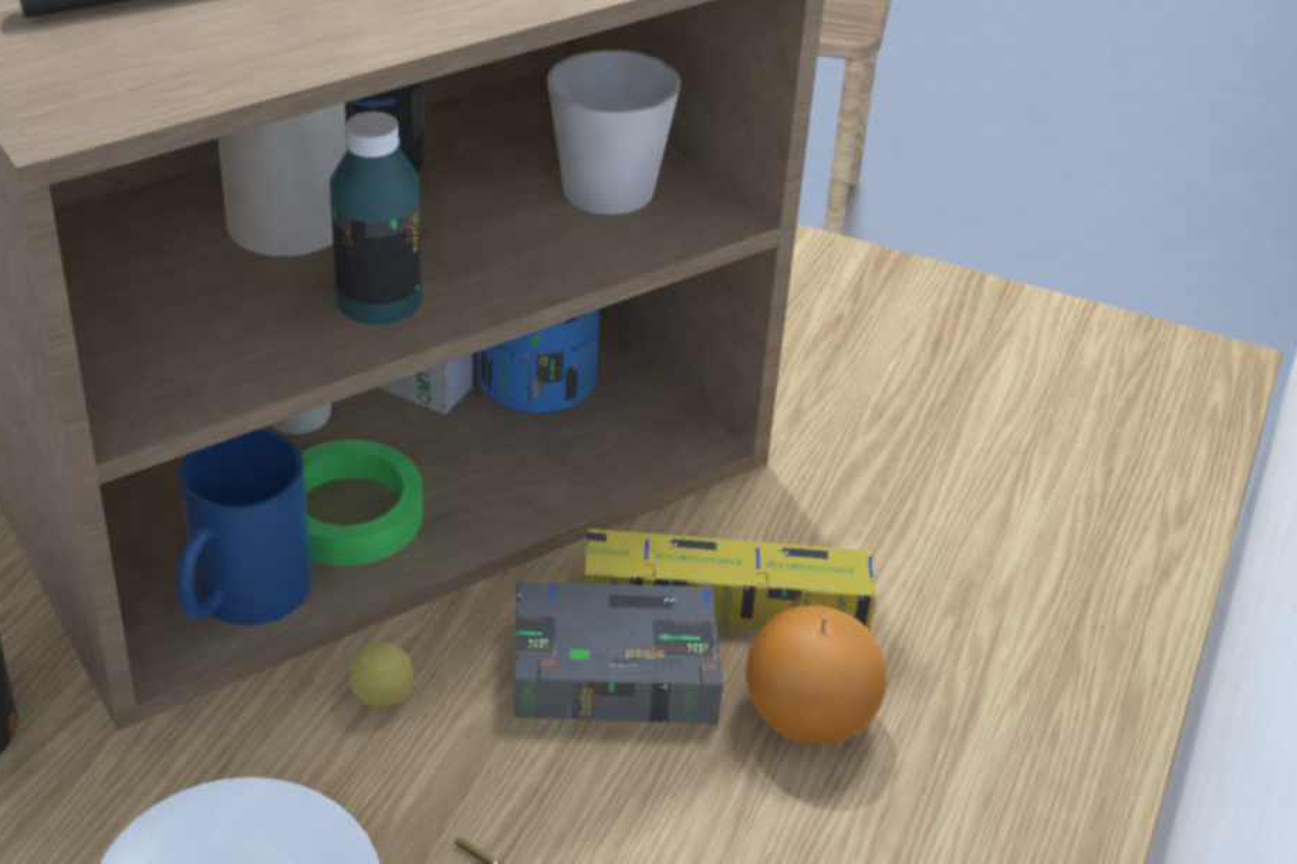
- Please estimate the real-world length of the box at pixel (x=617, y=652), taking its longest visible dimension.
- 12.4 cm
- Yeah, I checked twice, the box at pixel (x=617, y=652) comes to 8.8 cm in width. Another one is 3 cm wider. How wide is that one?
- 11.8 cm
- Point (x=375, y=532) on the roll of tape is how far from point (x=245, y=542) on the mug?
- 11 cm
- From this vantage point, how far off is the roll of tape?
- 117 cm
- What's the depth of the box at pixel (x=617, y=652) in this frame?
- 108.1 cm
